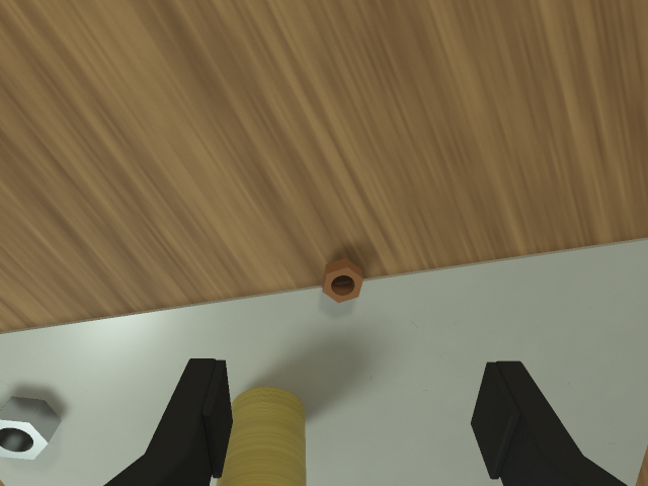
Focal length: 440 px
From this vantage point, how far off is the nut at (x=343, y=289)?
roughly 23 centimetres
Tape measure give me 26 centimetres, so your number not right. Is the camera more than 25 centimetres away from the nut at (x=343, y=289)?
yes
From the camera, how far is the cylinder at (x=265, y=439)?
roughly 26 centimetres
